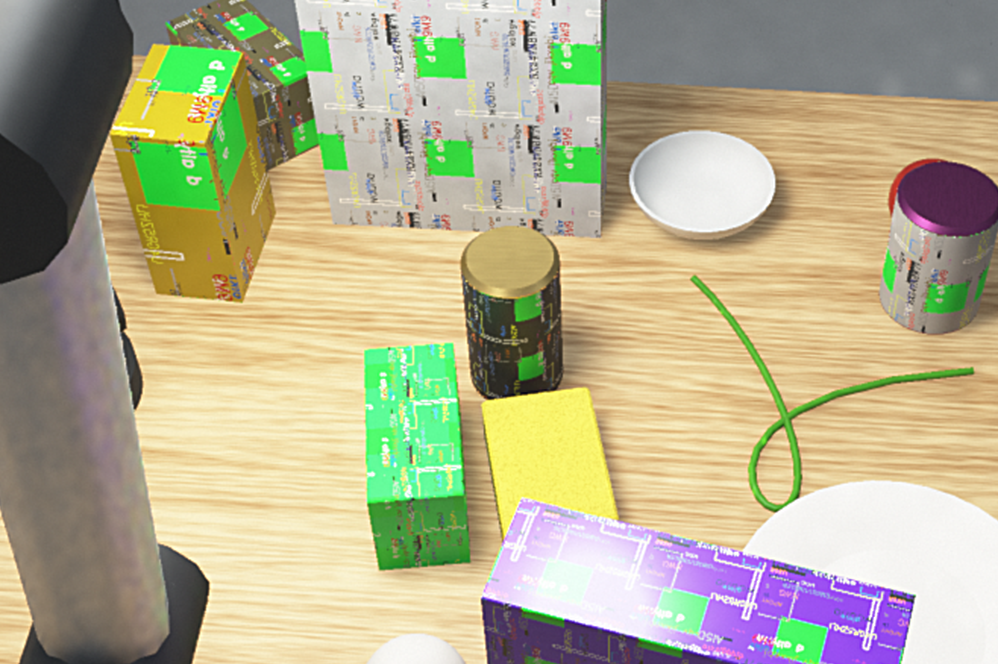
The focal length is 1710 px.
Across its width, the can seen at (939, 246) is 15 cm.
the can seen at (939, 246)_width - 15 cm.
